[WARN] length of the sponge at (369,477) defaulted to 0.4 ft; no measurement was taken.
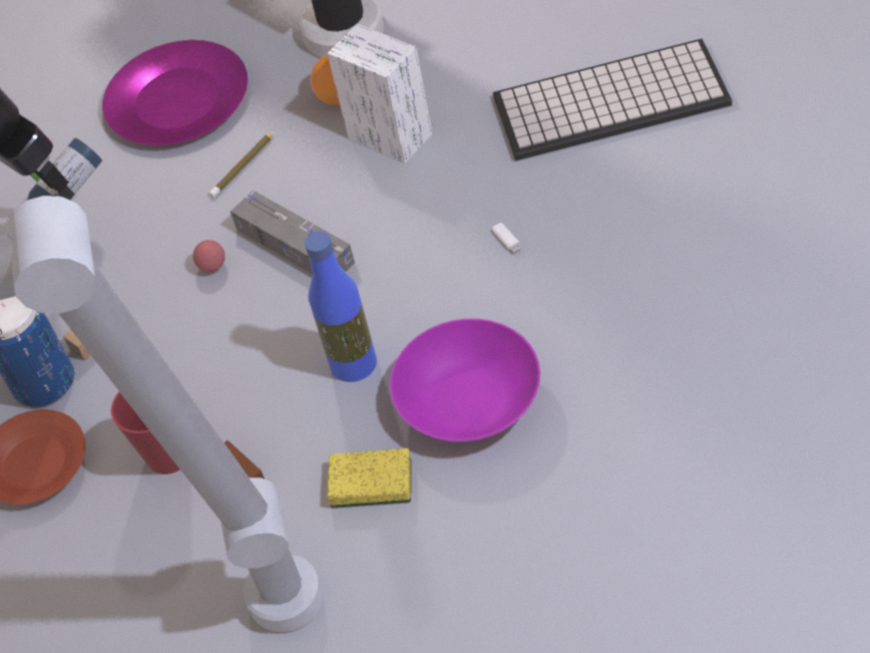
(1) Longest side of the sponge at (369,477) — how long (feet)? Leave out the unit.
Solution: 0.3
